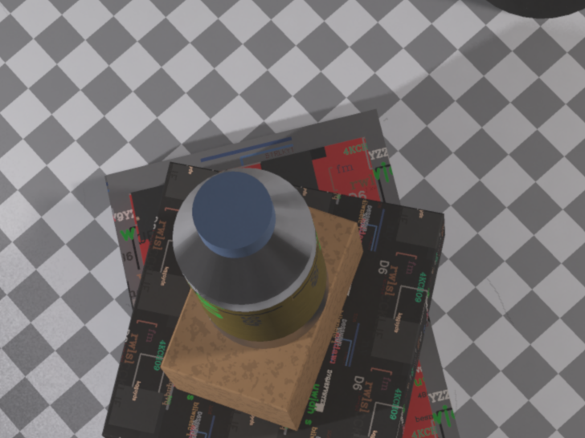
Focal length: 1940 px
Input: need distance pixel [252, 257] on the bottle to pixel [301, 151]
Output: Looks like 22.9 cm.
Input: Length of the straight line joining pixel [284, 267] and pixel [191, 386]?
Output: 12.8 cm or so.
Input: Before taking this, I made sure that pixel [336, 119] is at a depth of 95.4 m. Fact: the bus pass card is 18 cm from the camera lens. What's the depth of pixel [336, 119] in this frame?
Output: 95.4 m can't be right. It looks like about 95.4 cm.
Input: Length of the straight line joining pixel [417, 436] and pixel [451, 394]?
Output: Estimated: 4.4 cm.
